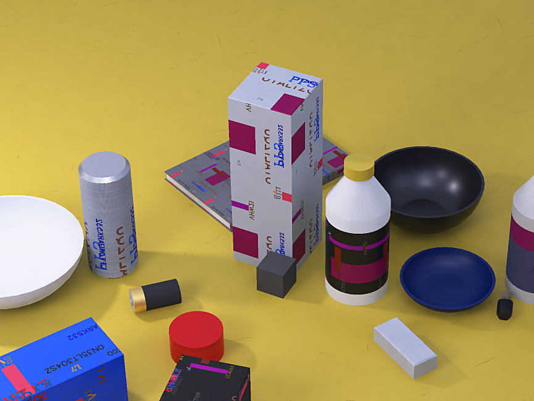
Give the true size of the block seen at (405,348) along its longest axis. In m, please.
Around 0.07 metres.
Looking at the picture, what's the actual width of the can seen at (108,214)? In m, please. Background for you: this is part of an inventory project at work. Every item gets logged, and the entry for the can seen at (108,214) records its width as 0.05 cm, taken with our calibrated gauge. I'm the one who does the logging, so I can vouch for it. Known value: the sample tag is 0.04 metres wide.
About 0.05 metres, going by the photo. Is 0.05 cm a typo?
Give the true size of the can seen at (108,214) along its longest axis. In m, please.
Around 0.14 metres.
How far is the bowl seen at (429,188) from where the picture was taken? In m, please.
Around 1.81 metres.
